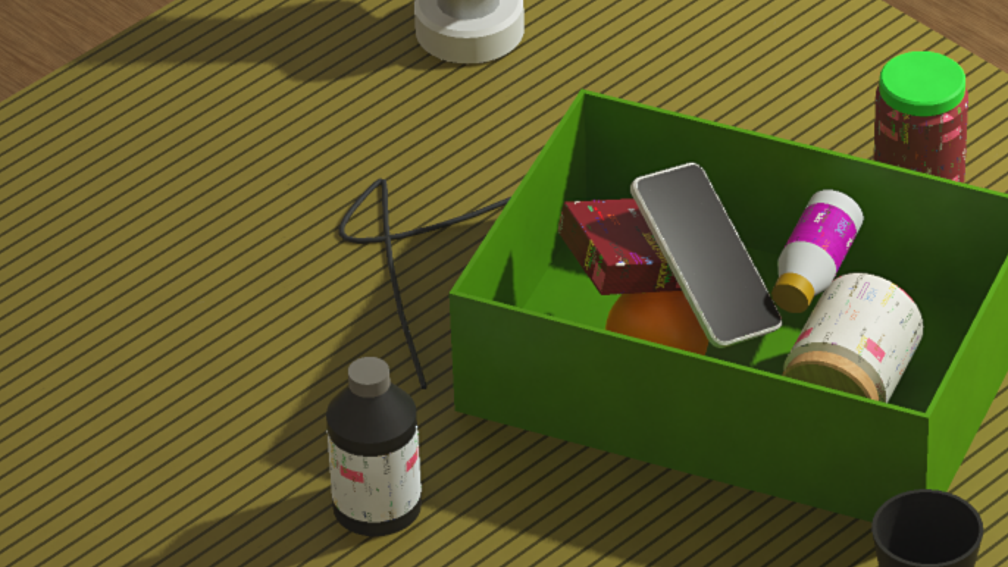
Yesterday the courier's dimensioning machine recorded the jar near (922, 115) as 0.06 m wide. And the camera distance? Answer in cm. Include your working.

Actual size ≈ 6.0 cm (your figure)
Edges: (874, 114), (965, 118)
Apparent size = √((965 - 874)² + (118 - 114)²) = 91 px
Focal length ≈ 4850 px
Distance = focal length × actual size / apparent size = 4850 × 6.0 / 91 = 319.8 cm
